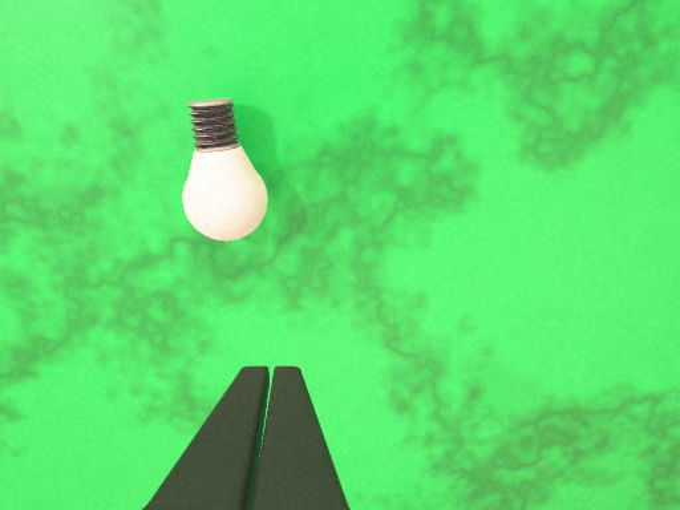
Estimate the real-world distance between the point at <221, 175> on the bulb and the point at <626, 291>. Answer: I get 5 in.
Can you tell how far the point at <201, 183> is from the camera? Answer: Depth: 5.5 in.
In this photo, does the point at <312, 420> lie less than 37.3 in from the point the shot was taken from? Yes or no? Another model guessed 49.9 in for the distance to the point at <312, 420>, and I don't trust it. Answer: yes
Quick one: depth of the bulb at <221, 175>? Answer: Somewhere near 5.5 in.
